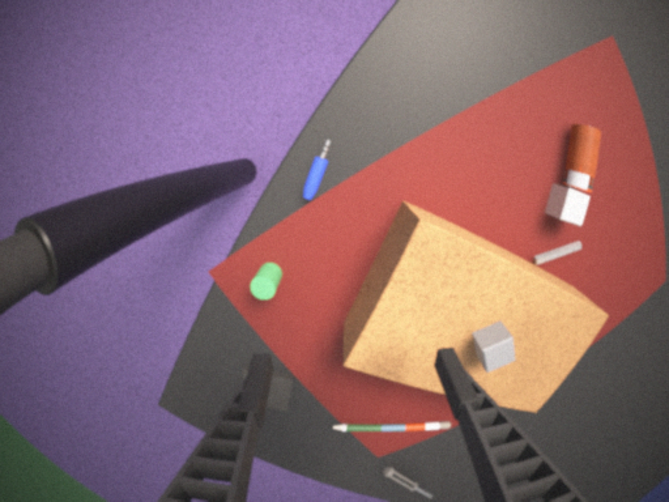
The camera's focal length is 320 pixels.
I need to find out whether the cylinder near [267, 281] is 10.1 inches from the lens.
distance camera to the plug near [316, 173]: 8.1 inches
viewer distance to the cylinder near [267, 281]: 8.5 inches
